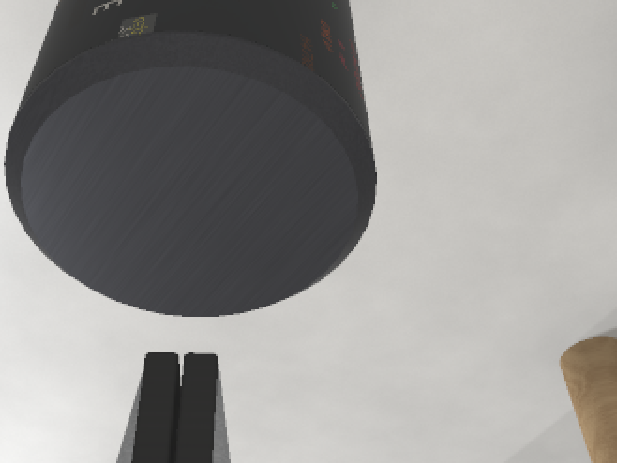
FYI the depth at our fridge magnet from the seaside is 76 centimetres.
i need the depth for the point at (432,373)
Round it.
It's 39 centimetres away.

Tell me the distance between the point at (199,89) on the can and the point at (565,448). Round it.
It's about 36 centimetres.

